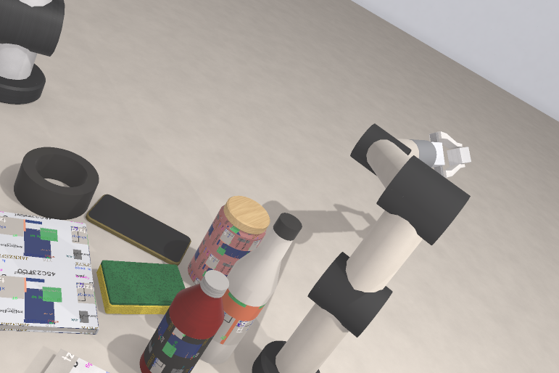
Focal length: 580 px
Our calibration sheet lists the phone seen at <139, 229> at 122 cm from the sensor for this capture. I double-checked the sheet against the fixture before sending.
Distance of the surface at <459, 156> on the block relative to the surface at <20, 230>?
Roughly 107 cm.
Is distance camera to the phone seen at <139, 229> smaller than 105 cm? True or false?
False.
